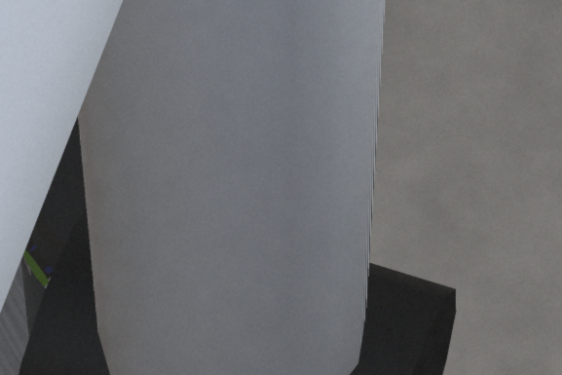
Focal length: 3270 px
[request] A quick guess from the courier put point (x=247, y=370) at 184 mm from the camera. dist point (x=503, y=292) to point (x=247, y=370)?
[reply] 1227 mm.
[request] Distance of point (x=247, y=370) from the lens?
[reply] 645 mm.
